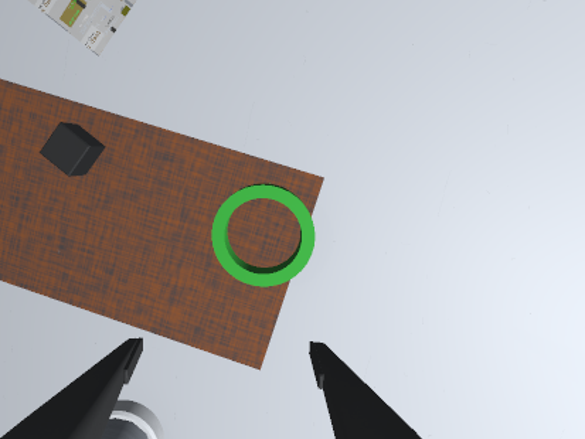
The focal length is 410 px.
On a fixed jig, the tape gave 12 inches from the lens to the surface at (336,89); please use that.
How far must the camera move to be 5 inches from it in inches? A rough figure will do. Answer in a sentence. Going by the figure you gave, it's 7 inches.
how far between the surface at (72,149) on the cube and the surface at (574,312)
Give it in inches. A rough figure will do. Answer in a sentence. I get 15 inches.
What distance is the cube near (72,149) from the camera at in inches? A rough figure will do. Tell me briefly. 11 inches.
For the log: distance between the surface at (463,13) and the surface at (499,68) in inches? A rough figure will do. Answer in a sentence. It comes to 2 inches.
